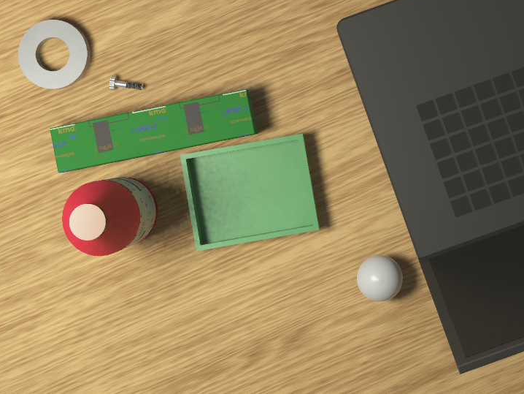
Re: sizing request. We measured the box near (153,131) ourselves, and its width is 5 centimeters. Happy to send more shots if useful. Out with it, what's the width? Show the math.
True span ≈ 5.0 cm (as stated)
No estimate is needed, so the answer is 5.0 cm.
